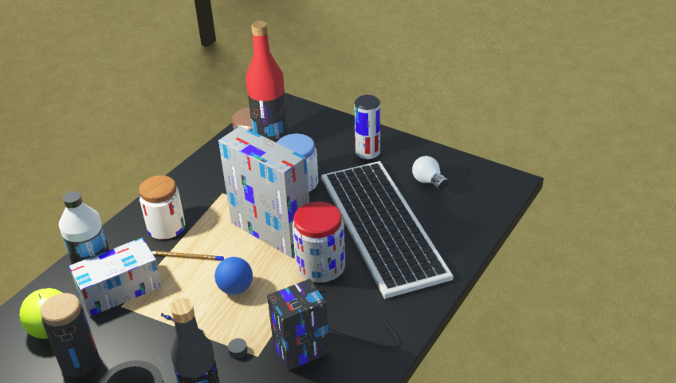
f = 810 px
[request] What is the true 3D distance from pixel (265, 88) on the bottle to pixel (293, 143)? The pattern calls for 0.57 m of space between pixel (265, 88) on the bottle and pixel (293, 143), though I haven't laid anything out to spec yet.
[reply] Around 0.12 m.
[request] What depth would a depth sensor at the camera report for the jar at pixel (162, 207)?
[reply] Around 1.49 m.
